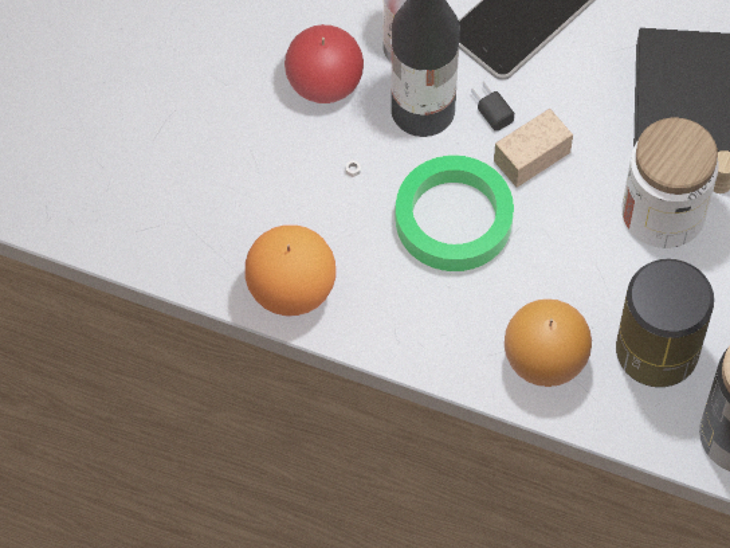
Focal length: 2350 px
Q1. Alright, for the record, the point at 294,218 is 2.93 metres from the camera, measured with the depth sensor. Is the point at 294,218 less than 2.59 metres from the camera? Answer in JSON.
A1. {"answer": false}

